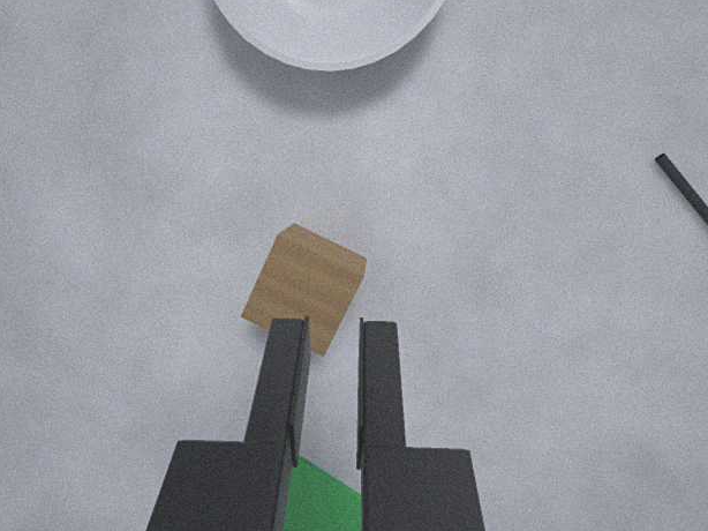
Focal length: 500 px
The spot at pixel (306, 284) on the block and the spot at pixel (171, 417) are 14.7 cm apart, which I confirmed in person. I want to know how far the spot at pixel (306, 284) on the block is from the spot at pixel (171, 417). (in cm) 14.7
